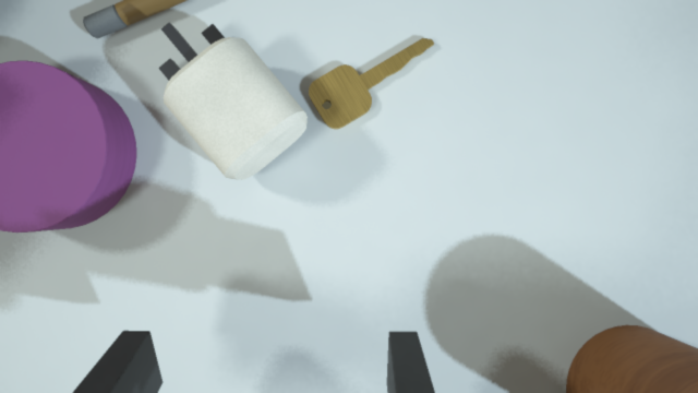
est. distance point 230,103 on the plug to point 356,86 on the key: 5.4 centimetres.
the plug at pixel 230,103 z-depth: 14.4 centimetres.
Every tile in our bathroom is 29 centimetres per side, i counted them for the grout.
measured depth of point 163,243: 17.6 centimetres.
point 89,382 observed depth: 11.7 centimetres.
